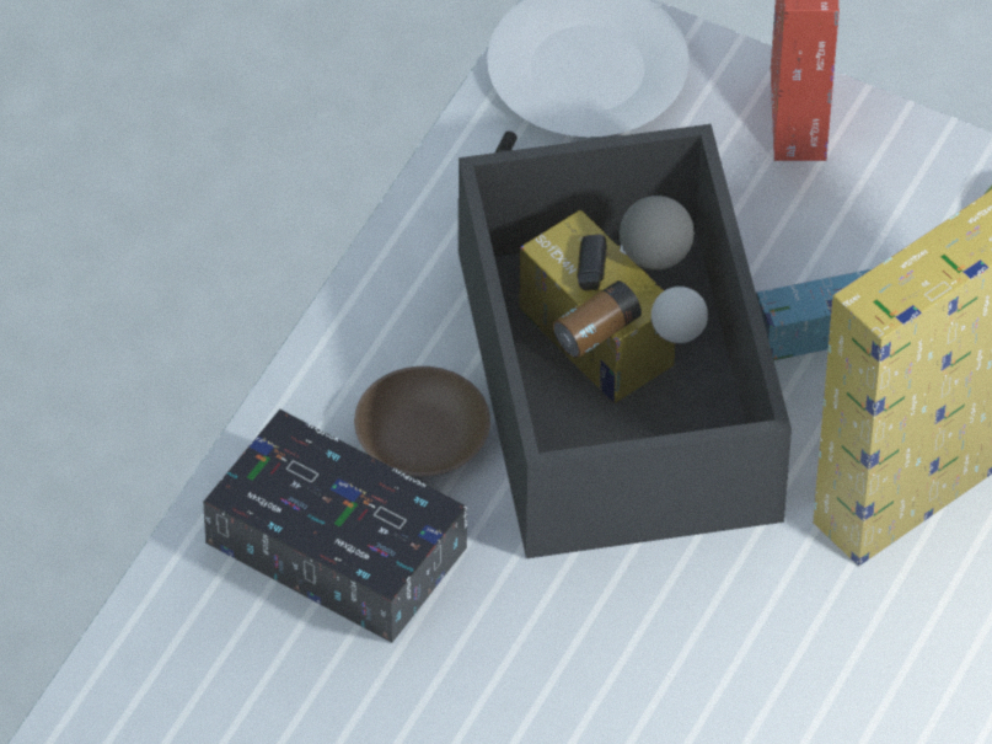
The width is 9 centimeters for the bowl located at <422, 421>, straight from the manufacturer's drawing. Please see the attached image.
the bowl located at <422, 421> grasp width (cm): 9
